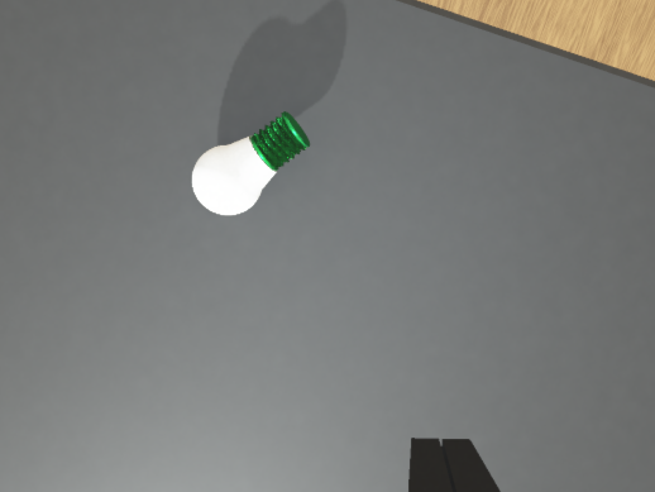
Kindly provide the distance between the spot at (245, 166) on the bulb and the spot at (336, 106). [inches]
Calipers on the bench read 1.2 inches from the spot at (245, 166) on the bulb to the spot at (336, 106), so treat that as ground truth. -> 1.2 inches
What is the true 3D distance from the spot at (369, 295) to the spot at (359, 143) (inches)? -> around 1.7 inches
